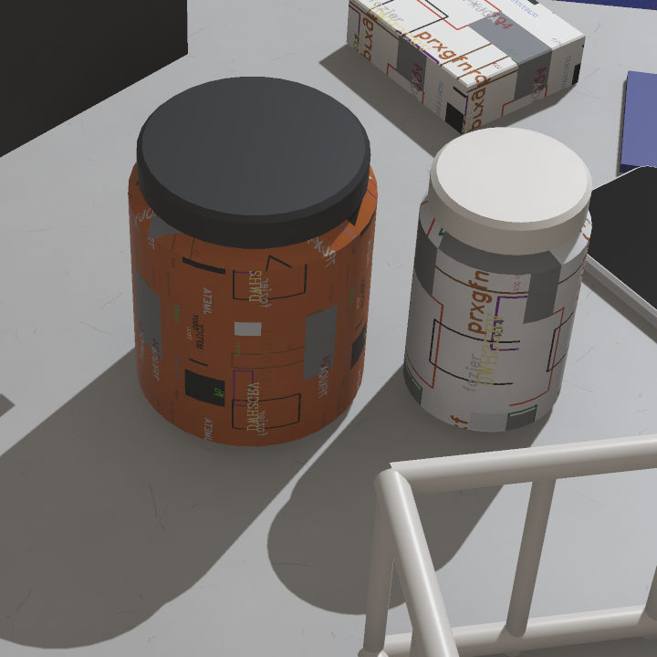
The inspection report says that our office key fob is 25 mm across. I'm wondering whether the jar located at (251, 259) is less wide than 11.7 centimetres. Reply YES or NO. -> YES
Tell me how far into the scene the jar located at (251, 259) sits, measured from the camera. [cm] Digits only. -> 59.9
